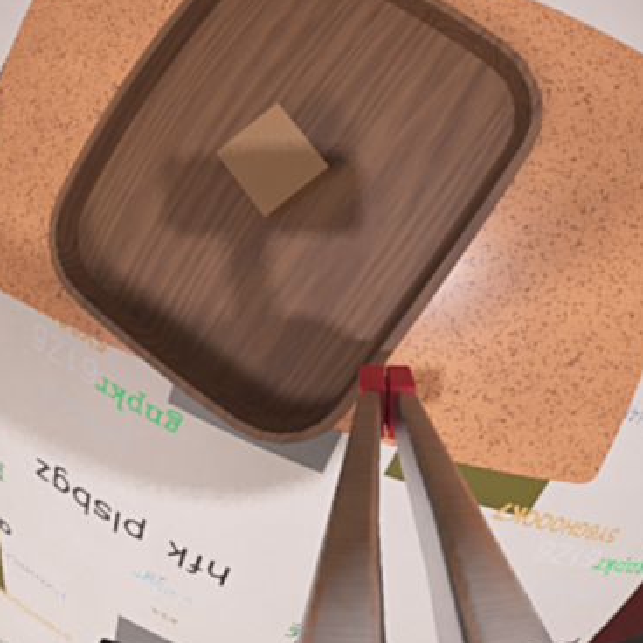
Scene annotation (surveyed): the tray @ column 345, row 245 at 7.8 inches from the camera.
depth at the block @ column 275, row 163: 6.7 inches
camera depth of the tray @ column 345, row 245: 7.8 inches
